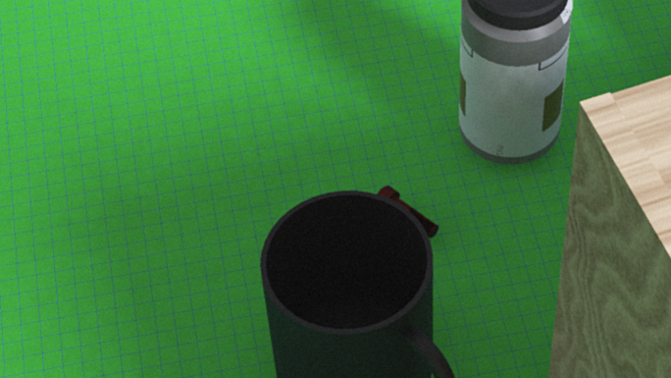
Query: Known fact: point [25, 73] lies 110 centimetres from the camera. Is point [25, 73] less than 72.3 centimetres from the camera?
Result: no
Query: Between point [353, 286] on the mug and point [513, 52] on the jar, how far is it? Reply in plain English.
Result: A straight line from point [513, 52] on the jar to point [353, 286] on the mug would be 16.9 centimetres long.
